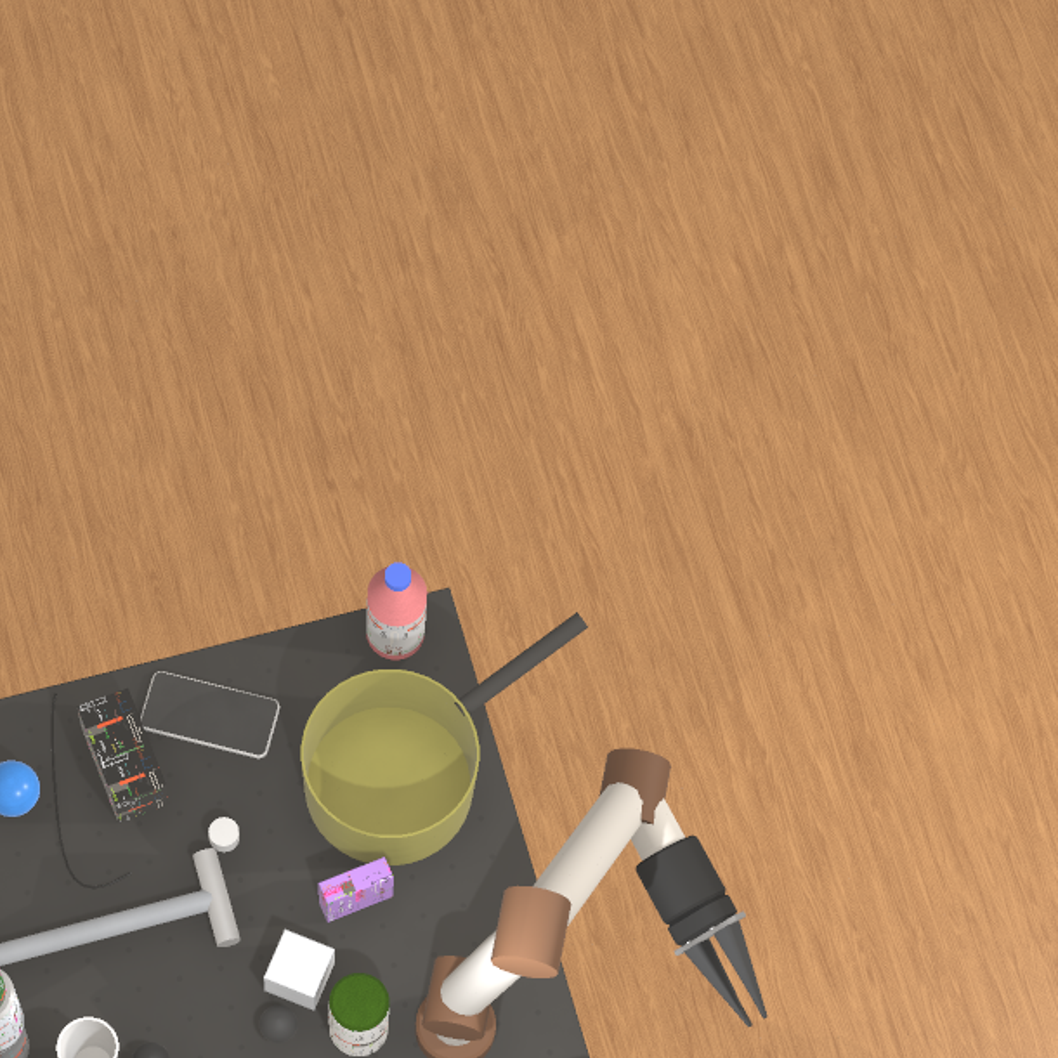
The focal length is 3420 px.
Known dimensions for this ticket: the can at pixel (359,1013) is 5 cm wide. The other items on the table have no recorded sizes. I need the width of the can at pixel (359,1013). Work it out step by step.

Real span = 5.0 cm (your figure)
So the width is 5.0 cm.
